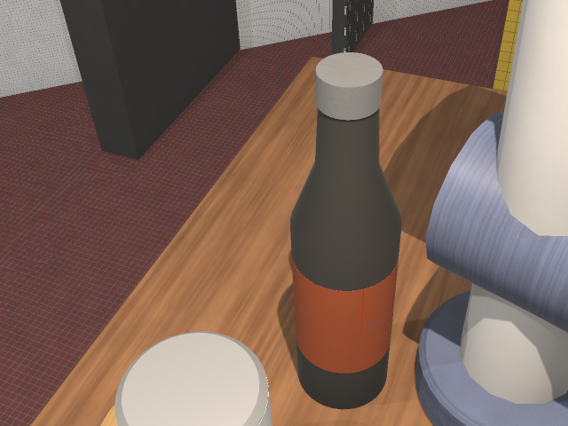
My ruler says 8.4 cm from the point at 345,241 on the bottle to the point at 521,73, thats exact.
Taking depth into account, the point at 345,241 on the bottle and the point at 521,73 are 8.4 cm apart.
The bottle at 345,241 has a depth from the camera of 24.9 cm.
